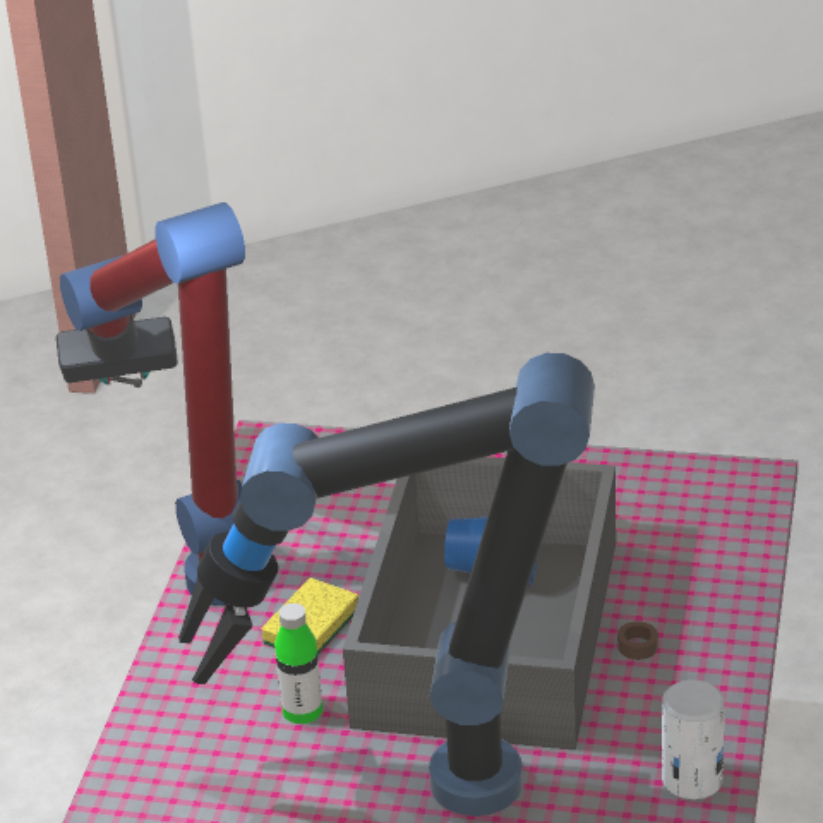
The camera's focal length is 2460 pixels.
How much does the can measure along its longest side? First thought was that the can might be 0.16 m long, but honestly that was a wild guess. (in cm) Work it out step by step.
Distance from the camera: about 266.2 cm
Edges: (693, 681), (693, 798)
Size in the image = 798 - 681 = 117 px
Actual size = distance from the camera * size in the image / focal length = 266.2 * 117 / 2460 = 12.7 cm
